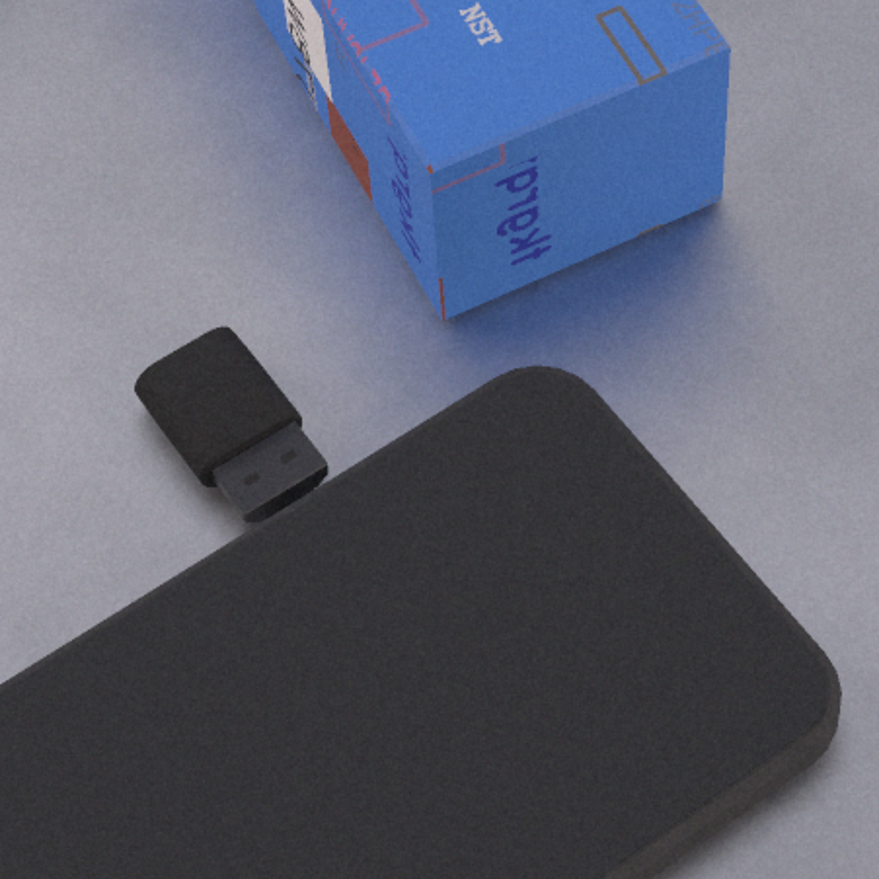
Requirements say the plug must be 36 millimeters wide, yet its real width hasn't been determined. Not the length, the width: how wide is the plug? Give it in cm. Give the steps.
Depth ~ 40.5 cm
Endpoints: (185, 462), (280, 390)
Span in pixels = sqrt((280 - 185)**2 + (462 - 390)**2) = 119 px
Focal length ~ 2850 px
Physical span = depth * span in pixels / focal length = 40.5 * 119 / 2850 = 1.7 cm
